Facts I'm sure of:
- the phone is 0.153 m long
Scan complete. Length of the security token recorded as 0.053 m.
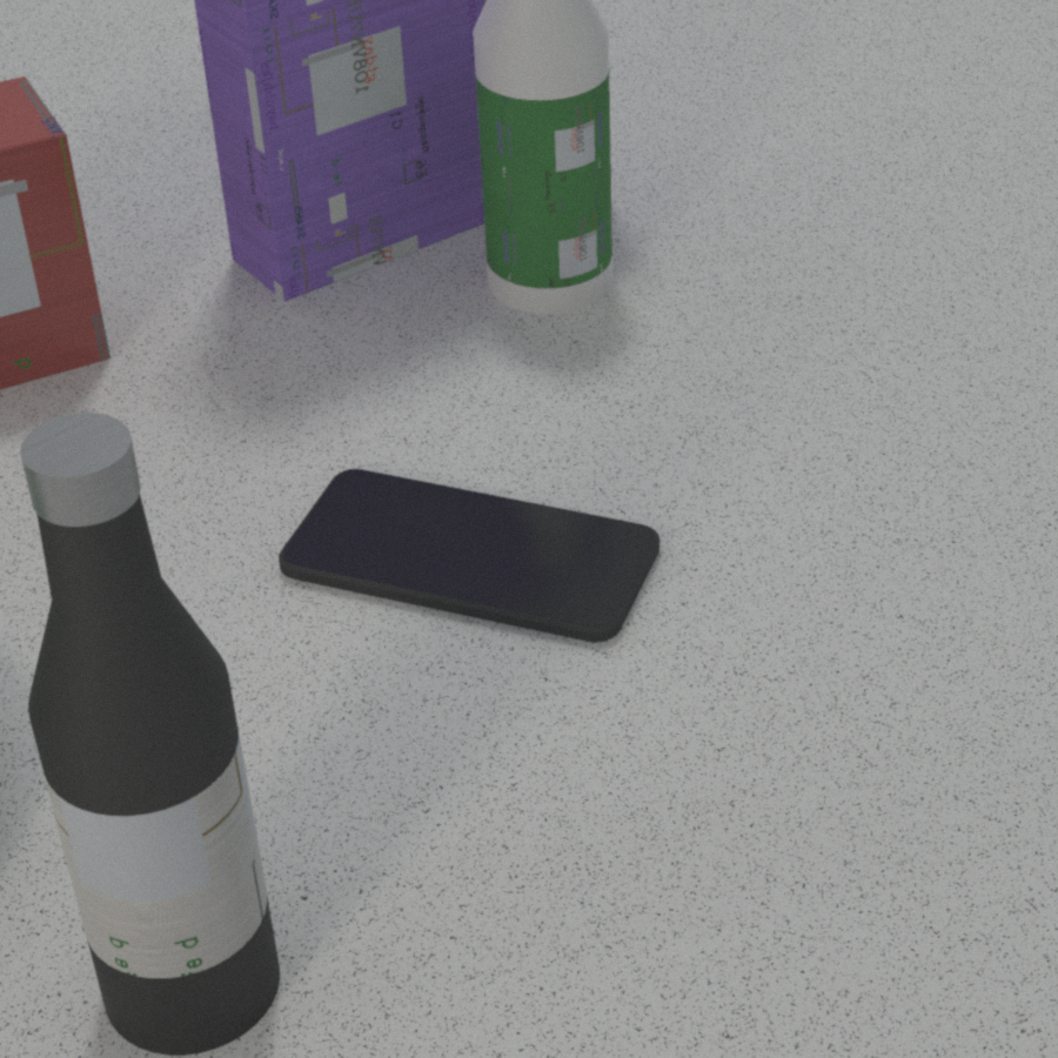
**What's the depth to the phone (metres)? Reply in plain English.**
The camera sees the phone at a depth of 0.887 m.

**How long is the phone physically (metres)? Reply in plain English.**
The span of the phone along its longest direction is 0.153 m.

